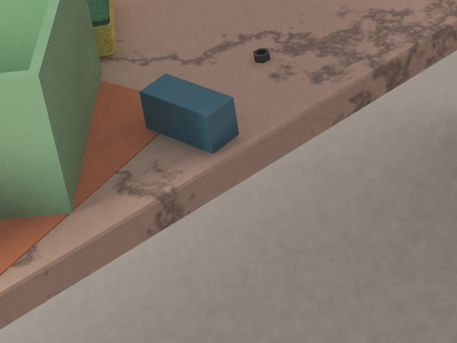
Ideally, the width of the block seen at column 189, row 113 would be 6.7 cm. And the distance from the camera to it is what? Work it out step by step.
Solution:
Physical span ~ 4.5 cm
Endpoints: (179, 140), (199, 85)
Span in the image = sqrt((199 - 179)**2 + (140 - 85)**2) = 59 px
Focal length ~ 1410 px
Depth = focal length * physical span / span in the image = 1410 * 4.5 / 59 = 107.5 cm
